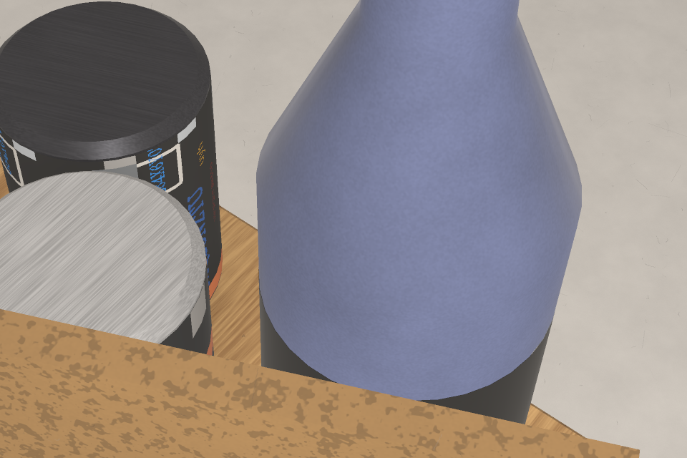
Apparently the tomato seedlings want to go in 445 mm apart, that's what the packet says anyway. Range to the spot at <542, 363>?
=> 1233 mm
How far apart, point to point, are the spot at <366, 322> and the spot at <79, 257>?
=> 126 mm
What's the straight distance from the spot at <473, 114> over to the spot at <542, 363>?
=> 990 mm
